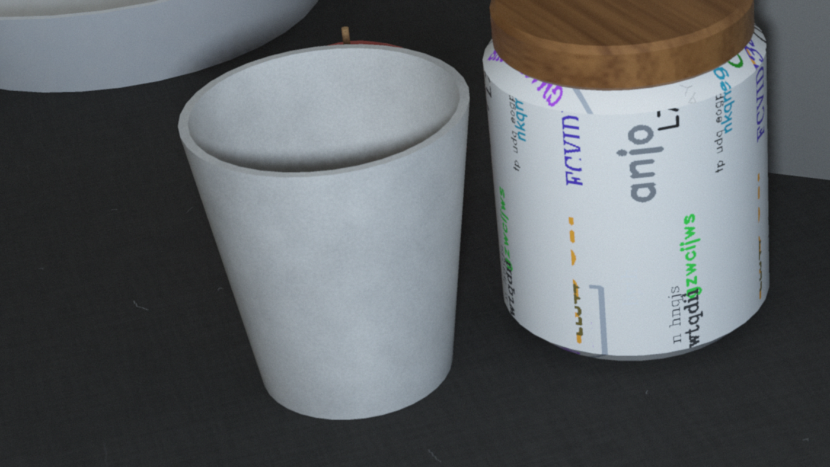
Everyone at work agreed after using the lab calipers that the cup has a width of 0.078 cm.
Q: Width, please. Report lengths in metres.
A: Roughly 0.078m. The 0.078 cm figure must have the wrong number or unit.
